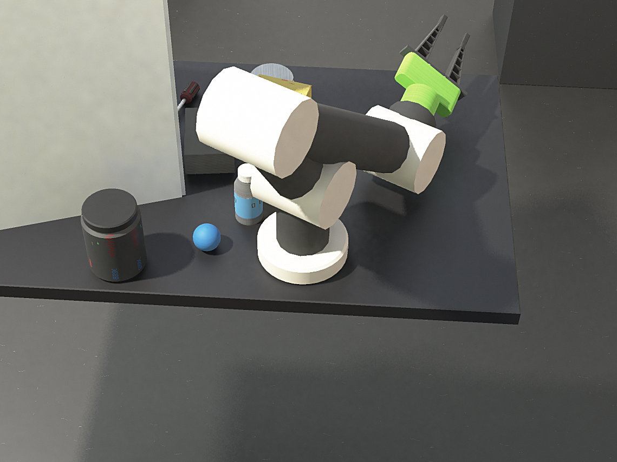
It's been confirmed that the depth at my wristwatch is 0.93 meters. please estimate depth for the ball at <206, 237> about 1.68 meters
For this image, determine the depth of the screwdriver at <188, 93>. about 1.93 meters
